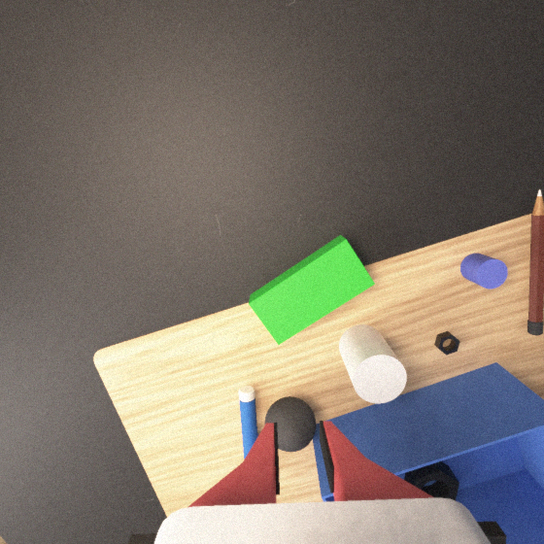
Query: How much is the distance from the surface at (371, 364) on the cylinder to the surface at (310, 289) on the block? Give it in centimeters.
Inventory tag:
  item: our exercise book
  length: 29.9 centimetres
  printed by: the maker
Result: 6.8 centimetres.
